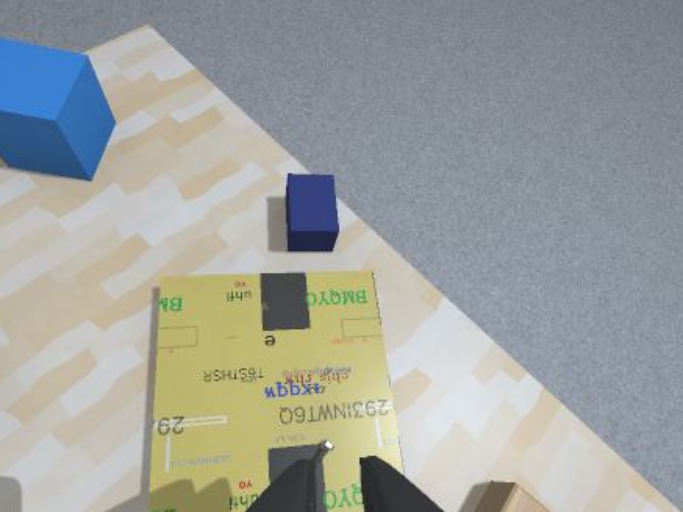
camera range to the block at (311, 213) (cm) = 27.9
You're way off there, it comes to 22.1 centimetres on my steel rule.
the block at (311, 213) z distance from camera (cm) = 22.1
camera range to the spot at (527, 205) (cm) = 108.2
